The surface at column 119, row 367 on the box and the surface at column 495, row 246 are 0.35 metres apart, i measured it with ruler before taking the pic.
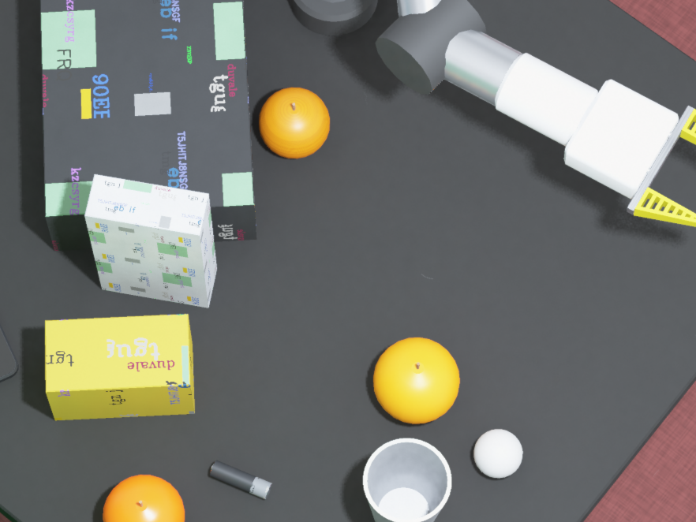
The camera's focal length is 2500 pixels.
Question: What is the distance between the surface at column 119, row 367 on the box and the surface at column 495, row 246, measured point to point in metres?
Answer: 0.35

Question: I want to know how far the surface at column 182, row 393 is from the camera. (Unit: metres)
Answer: 2.04

